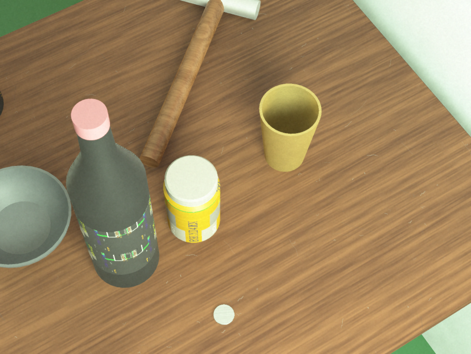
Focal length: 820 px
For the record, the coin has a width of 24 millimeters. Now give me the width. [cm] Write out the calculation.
Real size = 2.4 cm, as given
There's nothing to calculate: the width is 2.4 cm.
